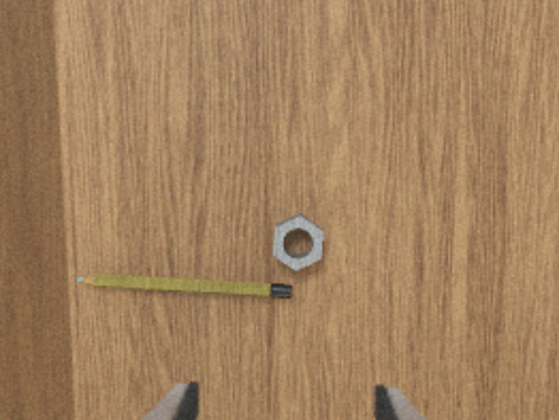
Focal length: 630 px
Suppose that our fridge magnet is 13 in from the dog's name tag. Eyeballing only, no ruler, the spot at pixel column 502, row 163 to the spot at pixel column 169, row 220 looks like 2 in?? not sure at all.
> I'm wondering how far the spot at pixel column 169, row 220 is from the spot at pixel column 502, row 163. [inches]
Around 9 in, point to point.
